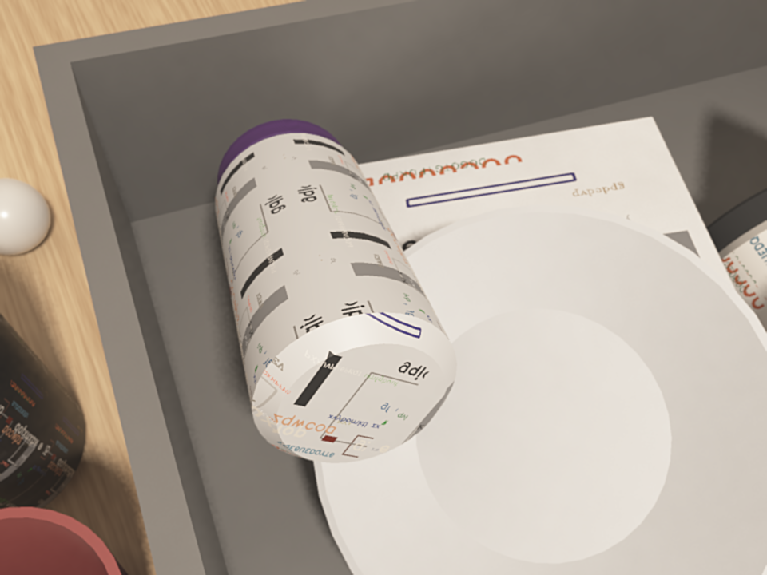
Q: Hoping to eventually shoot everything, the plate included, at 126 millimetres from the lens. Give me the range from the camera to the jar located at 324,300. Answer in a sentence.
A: The jar located at 324,300 is at a depth of 187 millimetres.
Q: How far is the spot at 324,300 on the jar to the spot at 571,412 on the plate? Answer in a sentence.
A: Taking depth into account, the spot at 324,300 on the jar and the spot at 571,412 on the plate are 124 millimetres apart.
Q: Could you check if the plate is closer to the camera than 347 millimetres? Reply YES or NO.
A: YES
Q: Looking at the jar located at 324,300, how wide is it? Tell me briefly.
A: The jar located at 324,300 measures 59 millimetres across.
